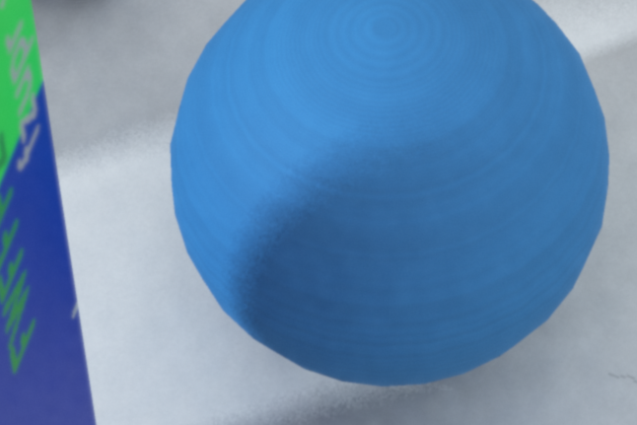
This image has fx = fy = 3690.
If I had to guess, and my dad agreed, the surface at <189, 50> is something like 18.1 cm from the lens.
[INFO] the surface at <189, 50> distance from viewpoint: 61.9 cm
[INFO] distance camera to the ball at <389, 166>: 52.8 cm
